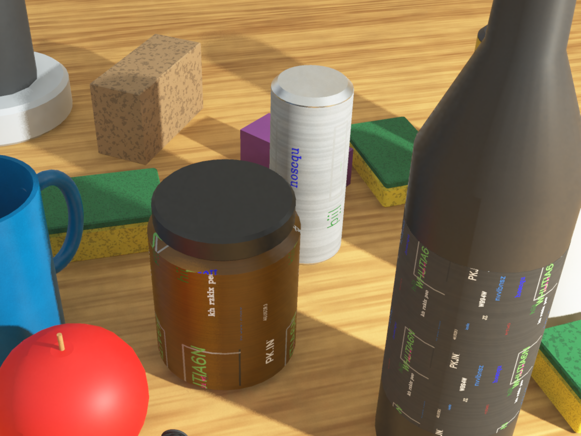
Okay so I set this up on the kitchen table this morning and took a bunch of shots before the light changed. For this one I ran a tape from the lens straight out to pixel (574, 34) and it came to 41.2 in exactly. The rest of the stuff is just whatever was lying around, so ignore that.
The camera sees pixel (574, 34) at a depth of 41.2 in.
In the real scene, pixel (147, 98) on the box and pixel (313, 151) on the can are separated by 8.6 in, point to point.
